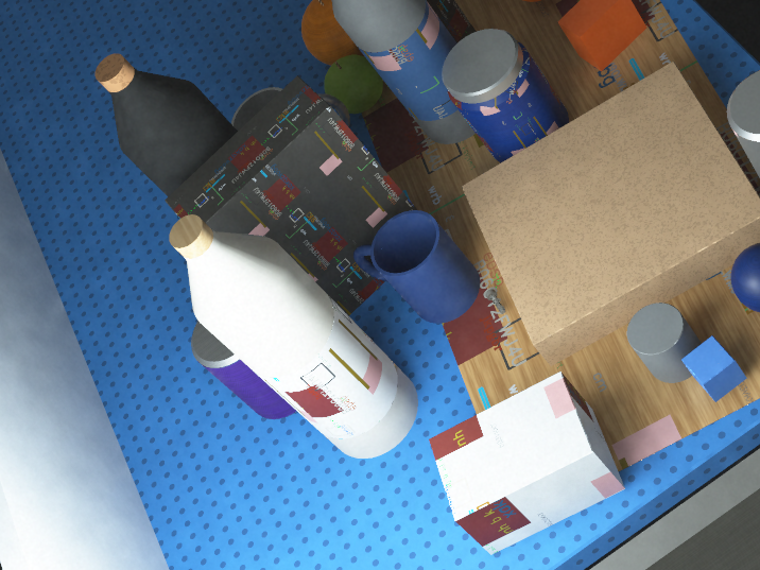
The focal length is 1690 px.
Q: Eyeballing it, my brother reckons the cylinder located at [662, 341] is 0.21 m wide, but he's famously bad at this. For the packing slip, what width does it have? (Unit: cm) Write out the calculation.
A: Depth ≈ 133.5 cm
Edges: (642, 359), (688, 325)
Apparent size = √((688 - 642)² + (359 - 325)²) = 57 px
Physical size = depth × apparent size / focal length = 133.5 × 57 / 1690 = 4.5 cm
